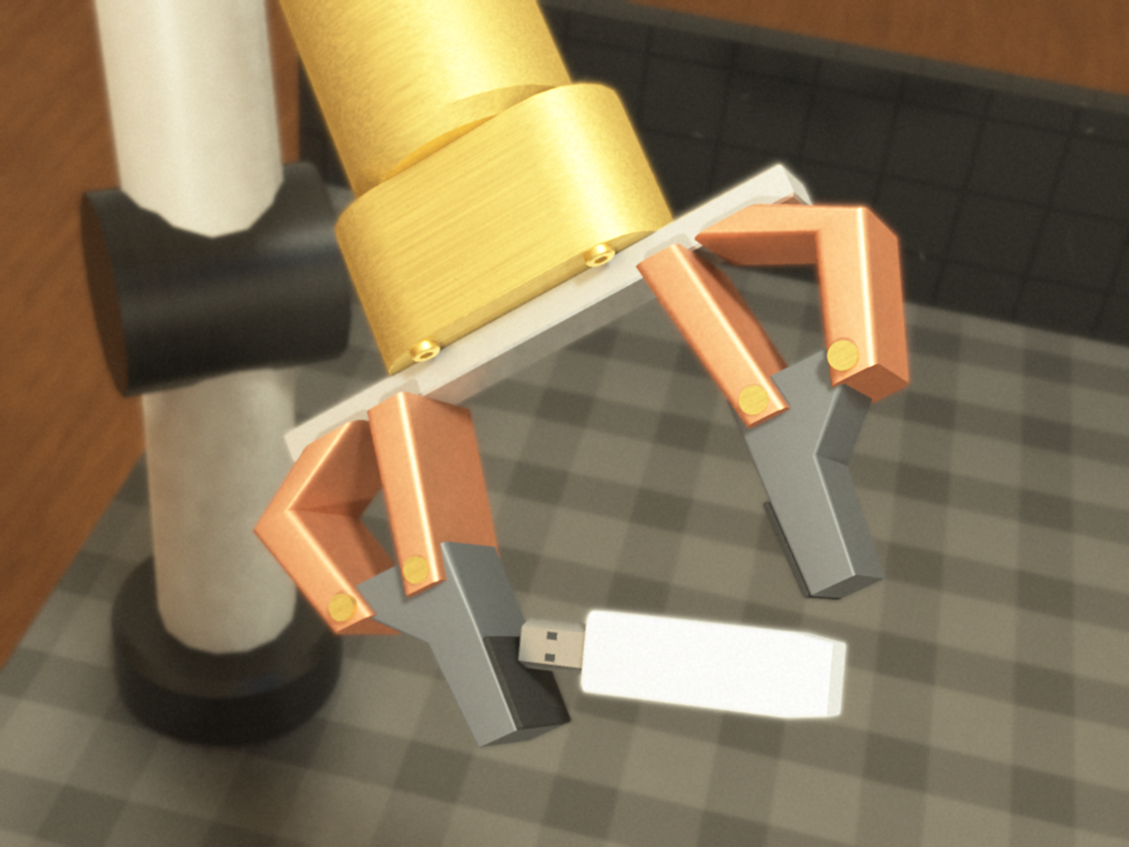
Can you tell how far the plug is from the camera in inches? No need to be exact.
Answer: 11 in
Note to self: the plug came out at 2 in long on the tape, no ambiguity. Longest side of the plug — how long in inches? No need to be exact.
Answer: 2 in
